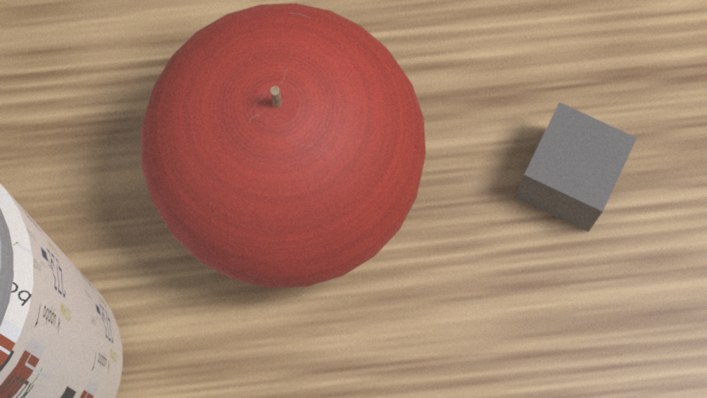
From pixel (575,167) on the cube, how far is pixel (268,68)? 10.5 cm.
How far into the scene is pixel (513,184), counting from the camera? 44.5 cm.
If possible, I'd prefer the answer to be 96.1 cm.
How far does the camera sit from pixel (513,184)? 44.5 cm.
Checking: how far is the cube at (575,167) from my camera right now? 41.9 cm.
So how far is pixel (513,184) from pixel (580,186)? 3.2 cm.
